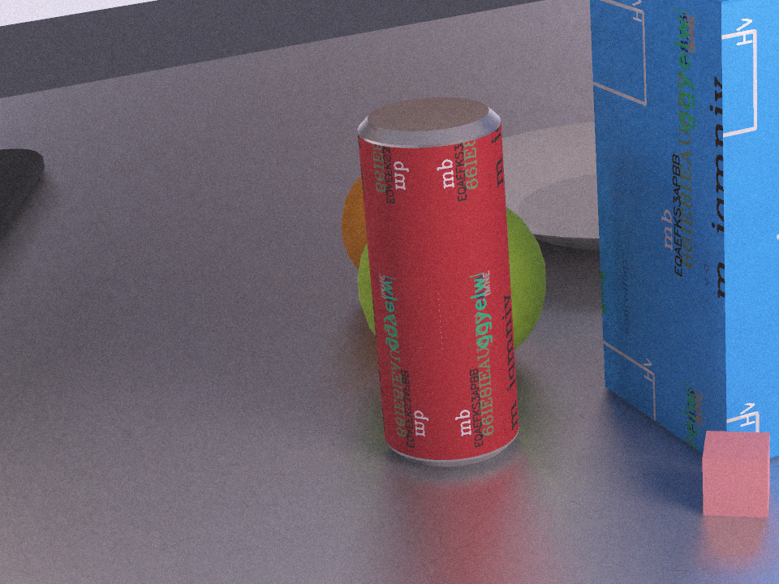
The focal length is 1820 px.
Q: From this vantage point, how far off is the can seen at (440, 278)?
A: About 26.1 inches
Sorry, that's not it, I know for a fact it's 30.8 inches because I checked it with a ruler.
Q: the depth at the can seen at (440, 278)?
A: 30.8 inches
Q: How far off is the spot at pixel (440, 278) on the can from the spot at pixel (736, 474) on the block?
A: About 5.9 inches
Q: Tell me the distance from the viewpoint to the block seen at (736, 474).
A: About 29.5 inches
